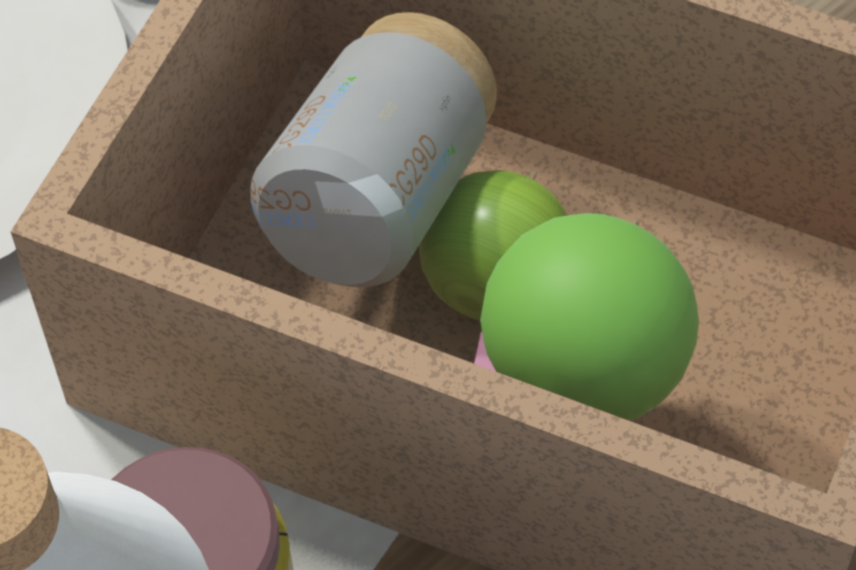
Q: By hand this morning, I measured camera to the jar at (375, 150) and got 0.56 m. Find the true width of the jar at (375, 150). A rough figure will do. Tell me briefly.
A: Measured across, the jar at (375, 150) comes to 0.05 m.
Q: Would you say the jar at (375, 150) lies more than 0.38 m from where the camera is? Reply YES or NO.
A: YES.
